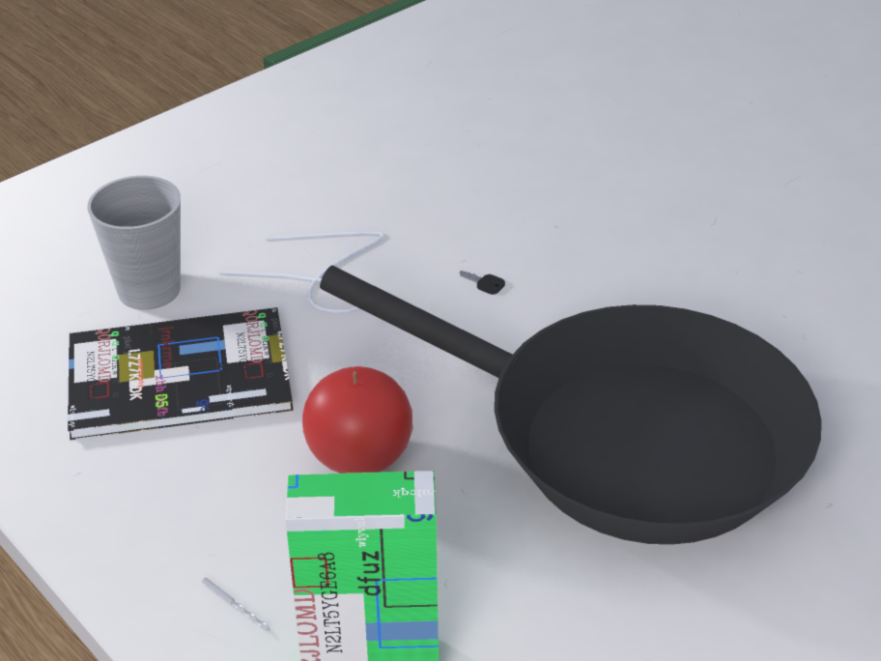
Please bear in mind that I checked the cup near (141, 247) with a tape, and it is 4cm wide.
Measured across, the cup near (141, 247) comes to 4cm.
